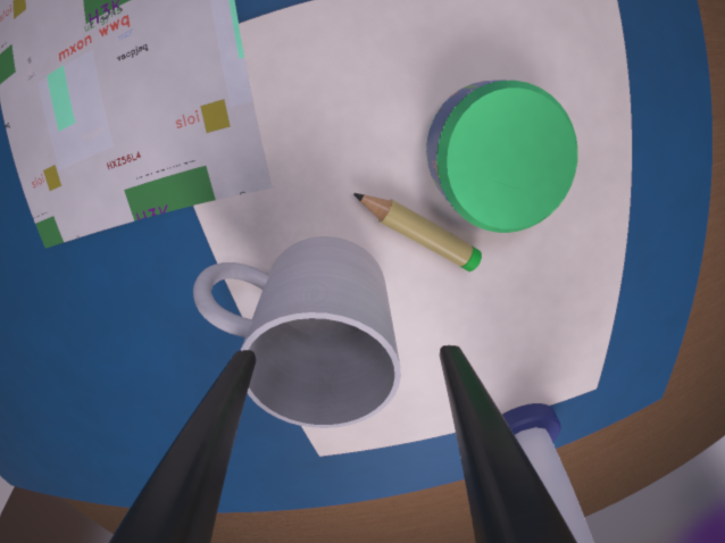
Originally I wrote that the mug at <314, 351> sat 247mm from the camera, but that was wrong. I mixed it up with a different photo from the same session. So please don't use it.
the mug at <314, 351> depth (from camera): 242mm
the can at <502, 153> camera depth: 168mm
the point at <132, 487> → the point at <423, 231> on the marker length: 567mm
